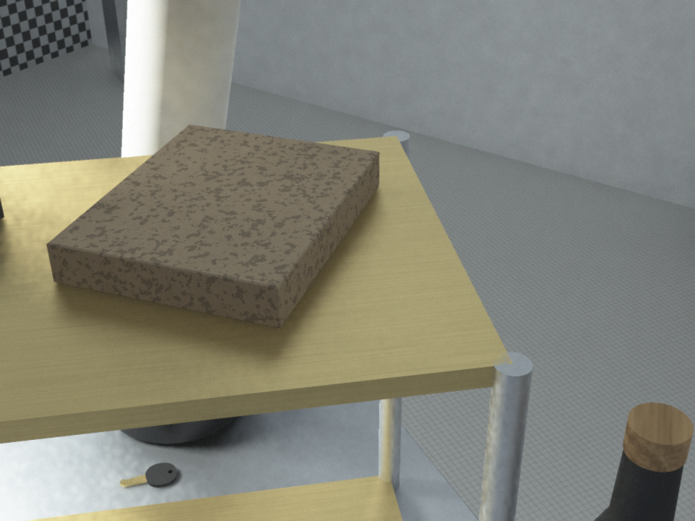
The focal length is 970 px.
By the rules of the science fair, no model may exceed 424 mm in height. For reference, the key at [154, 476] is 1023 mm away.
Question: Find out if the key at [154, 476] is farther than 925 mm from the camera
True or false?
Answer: true

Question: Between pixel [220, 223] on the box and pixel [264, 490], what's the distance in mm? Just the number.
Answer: 449

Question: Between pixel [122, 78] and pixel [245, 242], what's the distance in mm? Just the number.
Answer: 4504

